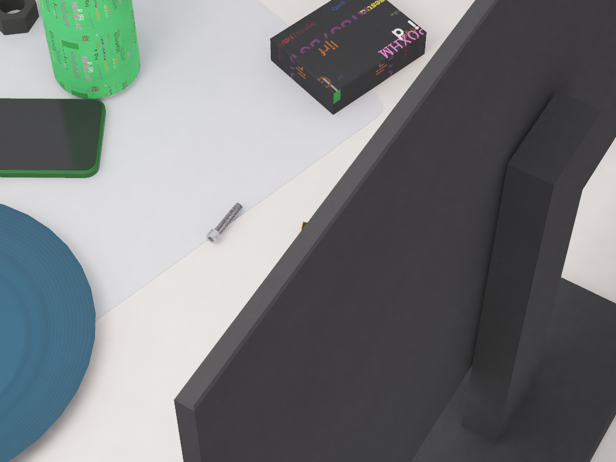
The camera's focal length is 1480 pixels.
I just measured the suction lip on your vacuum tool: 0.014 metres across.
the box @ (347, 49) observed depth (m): 1.1
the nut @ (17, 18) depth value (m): 1.13
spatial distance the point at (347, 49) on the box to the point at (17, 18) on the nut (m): 0.26
